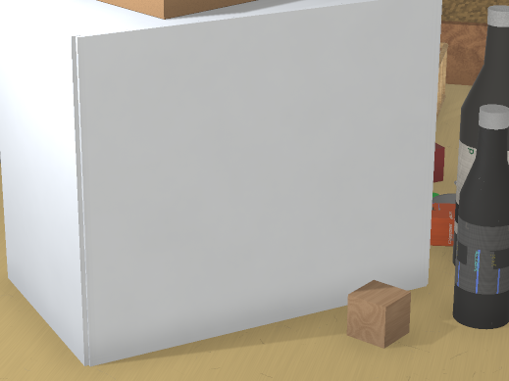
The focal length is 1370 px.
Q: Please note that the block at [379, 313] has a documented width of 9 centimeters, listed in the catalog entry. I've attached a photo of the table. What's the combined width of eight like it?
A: 72 centimeters.
